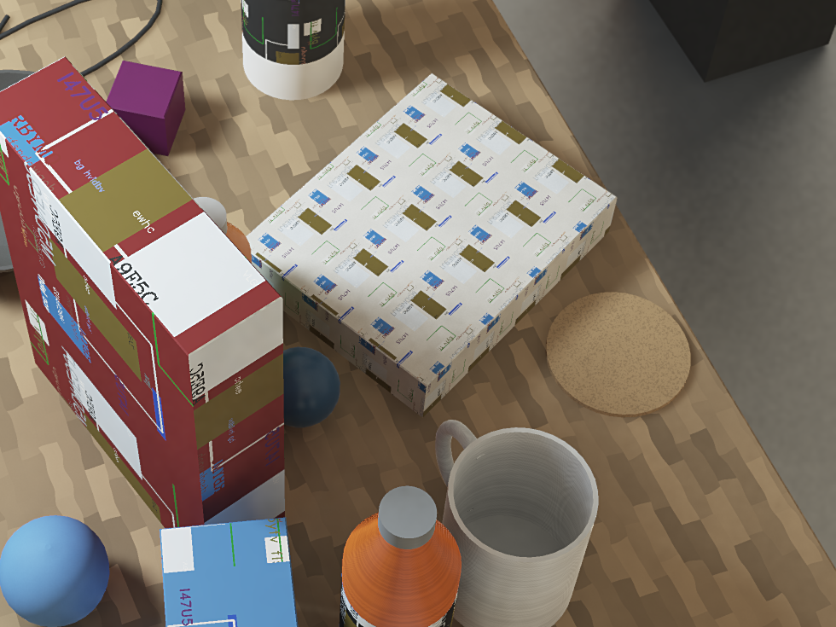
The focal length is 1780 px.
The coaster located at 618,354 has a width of 96mm.
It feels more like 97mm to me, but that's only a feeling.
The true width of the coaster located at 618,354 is 96mm.
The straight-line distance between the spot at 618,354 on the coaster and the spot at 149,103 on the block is 373mm.
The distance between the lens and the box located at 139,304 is 908mm.
